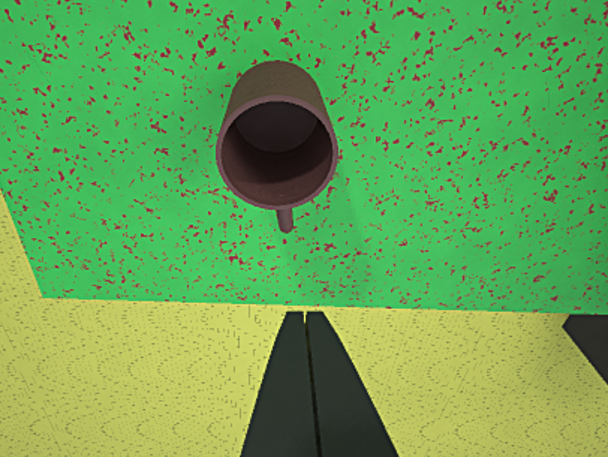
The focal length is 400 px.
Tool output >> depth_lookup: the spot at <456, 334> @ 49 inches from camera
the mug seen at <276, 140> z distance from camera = 9 inches
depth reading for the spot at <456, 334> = 49 inches
